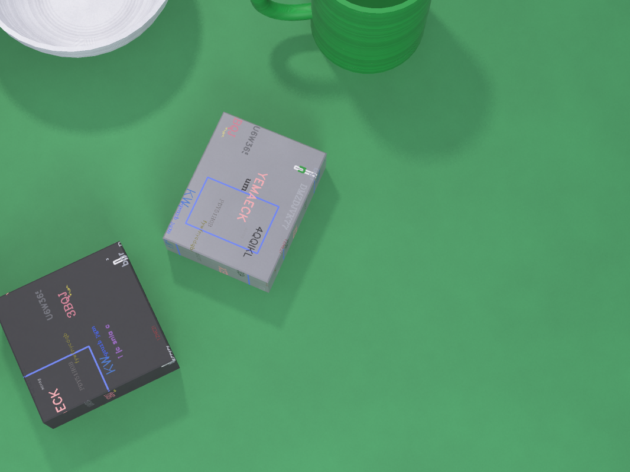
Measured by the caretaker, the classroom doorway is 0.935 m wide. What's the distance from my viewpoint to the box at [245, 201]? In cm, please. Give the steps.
Physical size ≈ 6.8 cm
Edge pixels: (192, 176), (299, 225)
Apparent size = √((299 - 192)² + (225 - 176)²) = 118 px
Focal length ≈ 1170 px
Depth = focal length · physical size / apparent size = 1170 · 6.8 / 118 = 67.4 cm
